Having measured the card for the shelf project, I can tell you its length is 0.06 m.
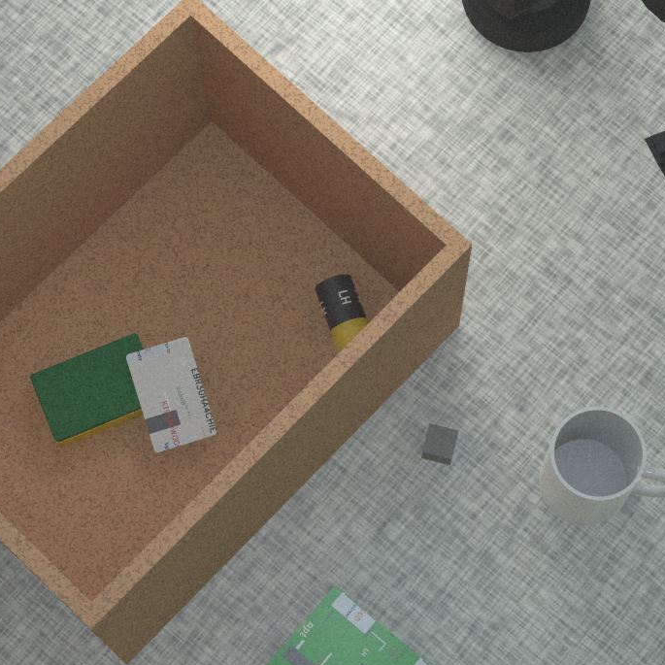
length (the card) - 0.06 m.
